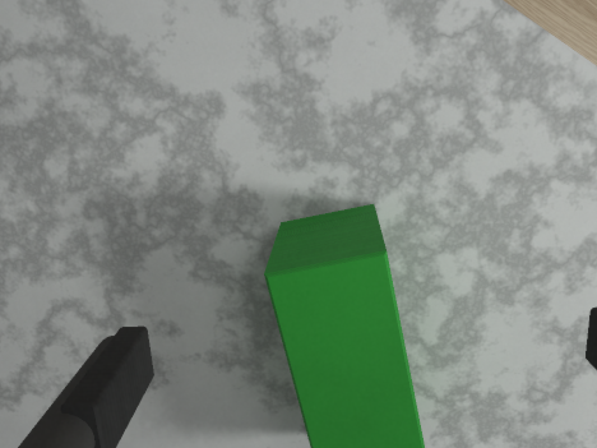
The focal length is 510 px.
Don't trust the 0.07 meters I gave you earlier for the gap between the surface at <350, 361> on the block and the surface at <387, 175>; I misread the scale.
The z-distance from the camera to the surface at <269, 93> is 0.25 meters.
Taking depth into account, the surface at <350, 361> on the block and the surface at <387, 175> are 0.1 meters apart.
